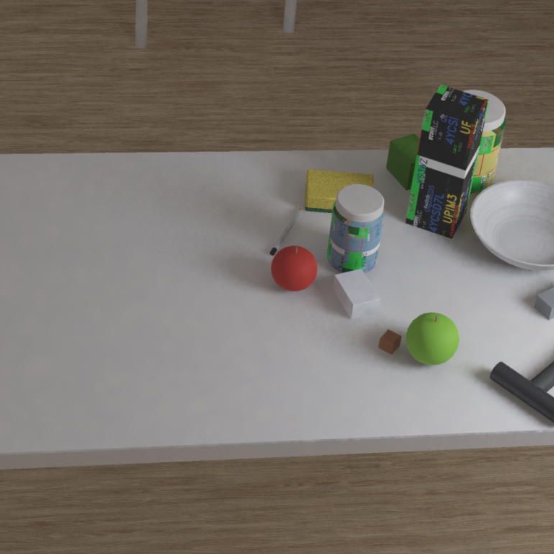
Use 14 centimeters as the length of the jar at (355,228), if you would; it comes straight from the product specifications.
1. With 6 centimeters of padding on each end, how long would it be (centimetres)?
26
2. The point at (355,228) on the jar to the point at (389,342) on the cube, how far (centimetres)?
19
